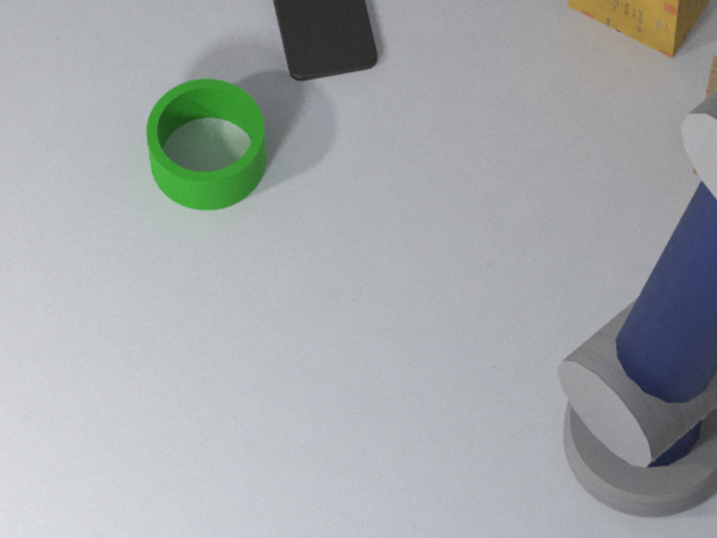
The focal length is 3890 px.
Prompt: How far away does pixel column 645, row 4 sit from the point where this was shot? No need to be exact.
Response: Around 3.1 m.

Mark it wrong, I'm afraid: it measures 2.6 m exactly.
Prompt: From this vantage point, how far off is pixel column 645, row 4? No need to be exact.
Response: 2.6 m.

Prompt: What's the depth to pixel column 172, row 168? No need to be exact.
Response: Around 2.6 m.

